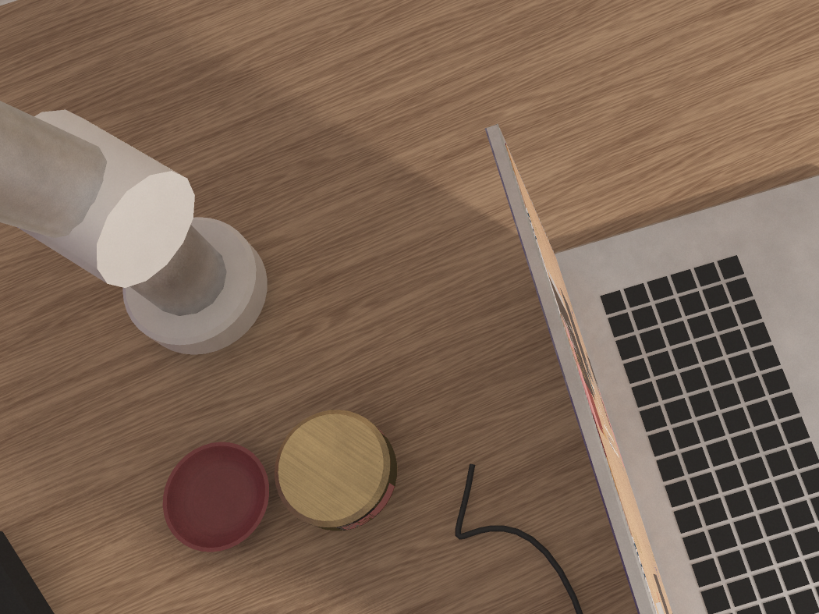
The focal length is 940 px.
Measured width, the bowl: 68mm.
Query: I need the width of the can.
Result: Around 75mm
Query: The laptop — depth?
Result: Around 581mm
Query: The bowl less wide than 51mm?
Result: No
